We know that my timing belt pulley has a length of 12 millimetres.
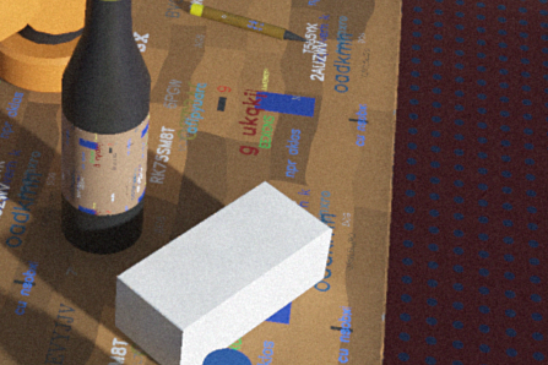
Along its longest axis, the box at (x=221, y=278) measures 151 millimetres.
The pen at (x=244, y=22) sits 1260 millimetres from the camera.
